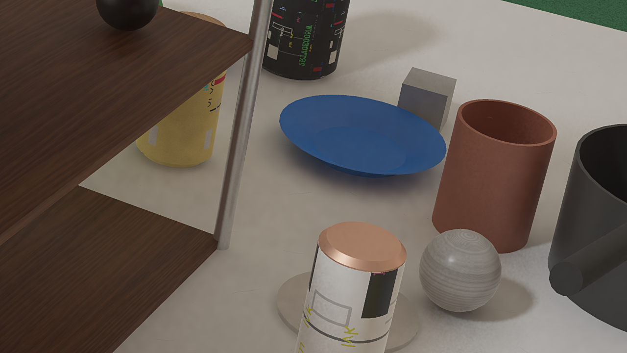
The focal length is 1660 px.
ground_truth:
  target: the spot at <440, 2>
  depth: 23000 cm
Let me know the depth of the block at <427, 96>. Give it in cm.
141.7 cm
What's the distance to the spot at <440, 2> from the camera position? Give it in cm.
About 172 cm, going by the photo. Is 23000 cm a typo?
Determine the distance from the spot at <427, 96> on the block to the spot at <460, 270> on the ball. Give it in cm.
30.2 cm
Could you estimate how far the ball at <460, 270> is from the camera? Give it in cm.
114.6 cm
